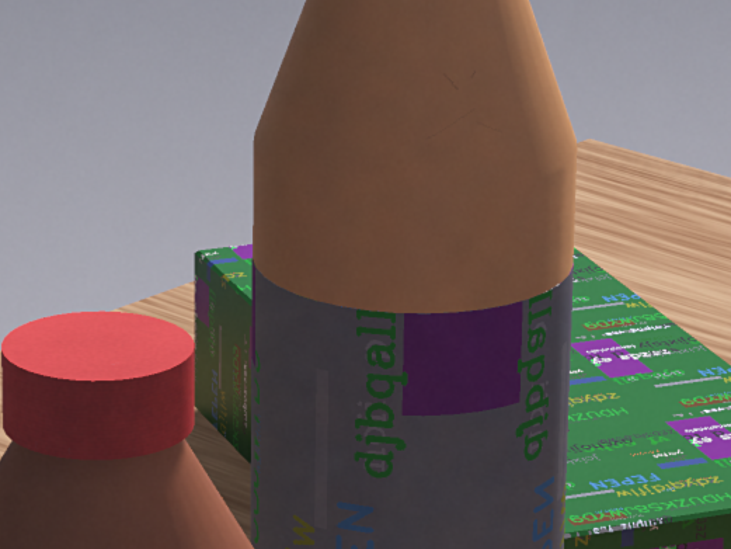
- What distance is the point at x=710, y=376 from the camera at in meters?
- 0.904 m
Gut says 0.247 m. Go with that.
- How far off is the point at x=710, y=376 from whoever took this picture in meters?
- 0.904 m
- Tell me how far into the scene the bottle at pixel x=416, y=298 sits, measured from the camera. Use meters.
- 0.729 m
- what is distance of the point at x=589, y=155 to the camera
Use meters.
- 1.182 m
